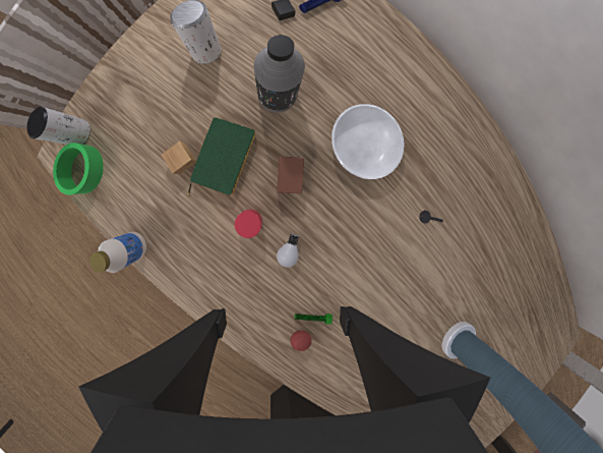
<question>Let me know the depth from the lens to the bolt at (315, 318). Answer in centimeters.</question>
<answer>48.2</answer>
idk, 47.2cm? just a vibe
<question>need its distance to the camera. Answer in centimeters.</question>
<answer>48.2</answer>
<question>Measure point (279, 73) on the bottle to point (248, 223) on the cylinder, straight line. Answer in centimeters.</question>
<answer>21.7</answer>
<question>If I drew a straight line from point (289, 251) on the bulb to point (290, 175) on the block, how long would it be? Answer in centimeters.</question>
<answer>12</answer>
